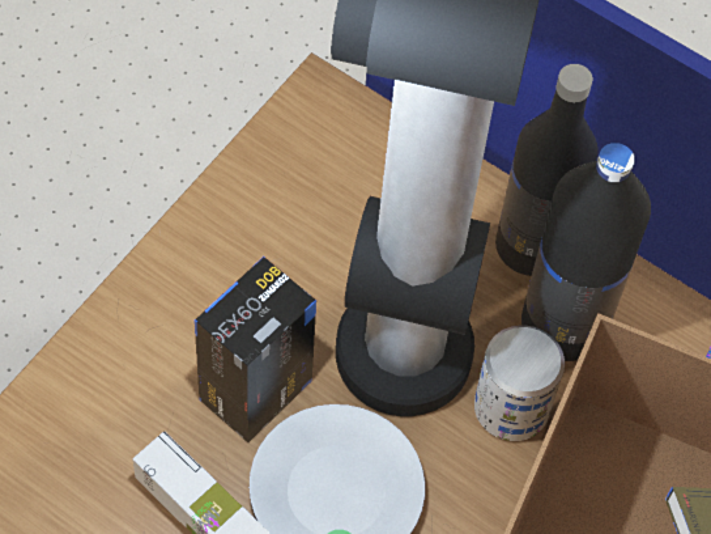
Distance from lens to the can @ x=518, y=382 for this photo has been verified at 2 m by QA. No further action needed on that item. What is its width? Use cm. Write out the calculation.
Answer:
Distance = 200.0 cm (your figure)
Edge pixels: (481, 374), (556, 392)
Size in pixels = sqrt((556 - 481)^2 + (392 - 374)^2) = 77 px
Focal length ≈ 1860 px
Real size = distance * size in pixels / focal length = 200.0 * 77 / 1860 = 8.3 cm
